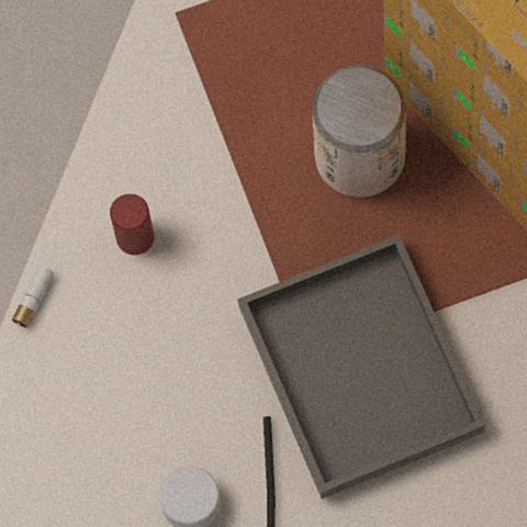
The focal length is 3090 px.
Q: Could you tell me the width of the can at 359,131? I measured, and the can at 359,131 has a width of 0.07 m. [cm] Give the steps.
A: Physical size = 7.0 cm (as stated)
No estimate is needed, so the answer is 7.0 cm.
